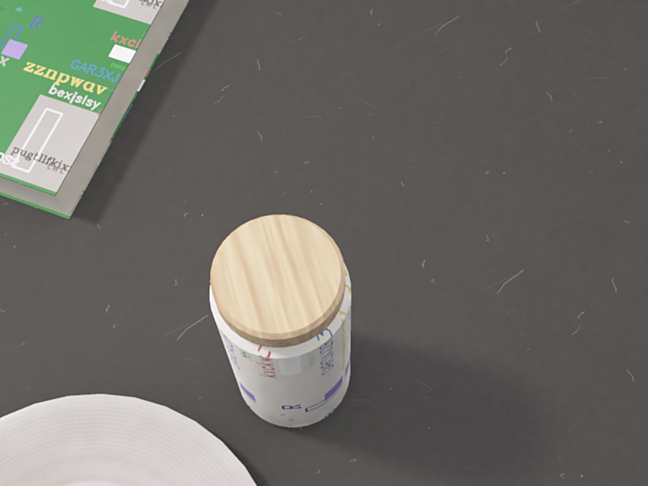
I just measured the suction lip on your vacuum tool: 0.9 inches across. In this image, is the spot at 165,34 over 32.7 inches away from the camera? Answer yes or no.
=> no
